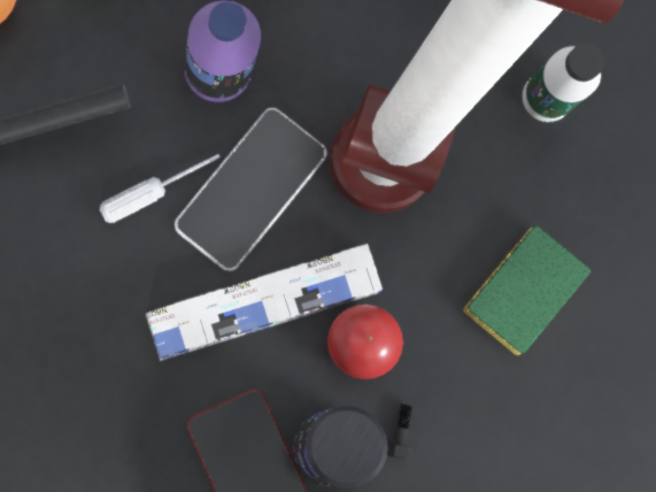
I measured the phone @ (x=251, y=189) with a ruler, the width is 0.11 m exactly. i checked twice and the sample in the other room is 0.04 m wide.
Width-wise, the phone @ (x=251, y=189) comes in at 0.11 m.
